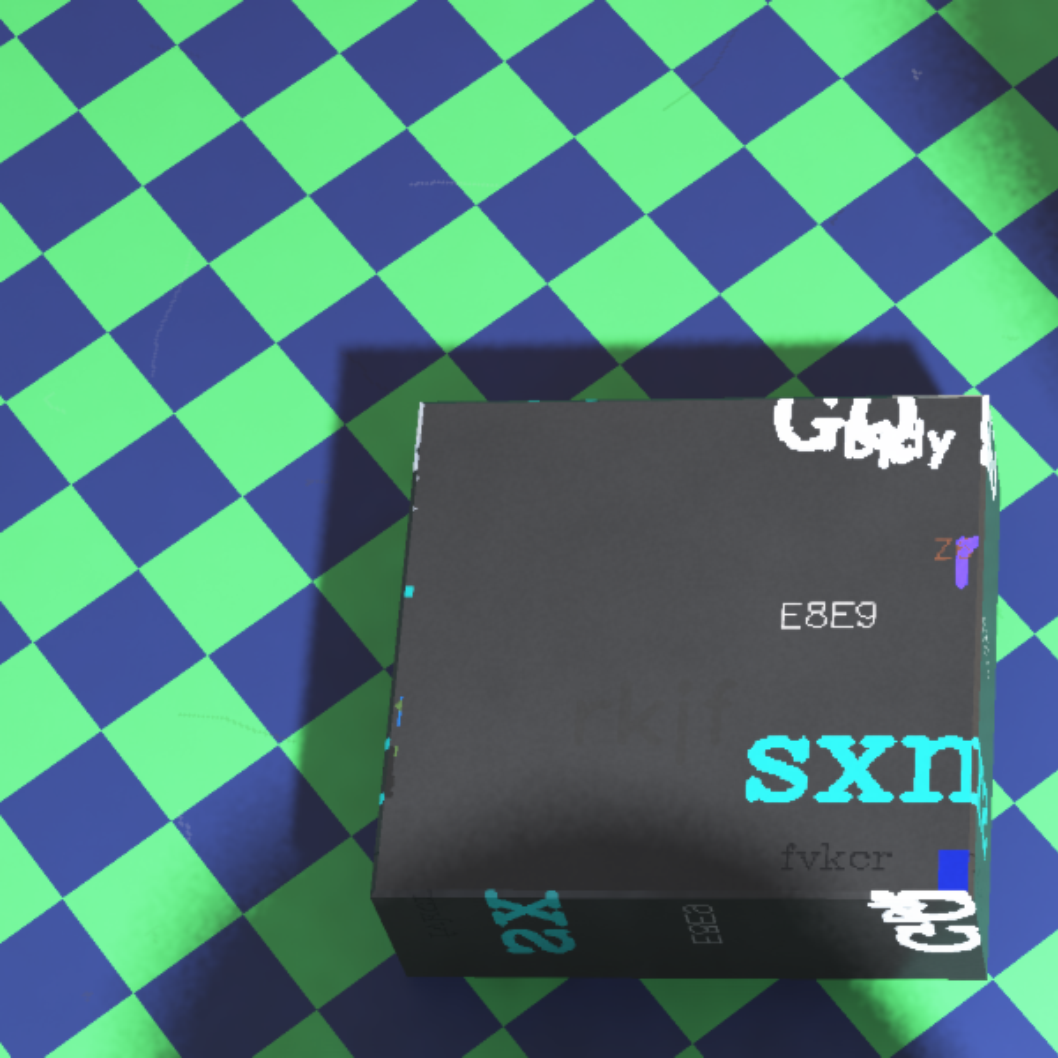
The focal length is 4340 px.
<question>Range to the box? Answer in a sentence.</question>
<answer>Along the camera's viewing axis, the box is 59.6 cm out.</answer>
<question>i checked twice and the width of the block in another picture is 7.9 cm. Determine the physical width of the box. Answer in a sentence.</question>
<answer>The width of the box is 8.3 cm.</answer>
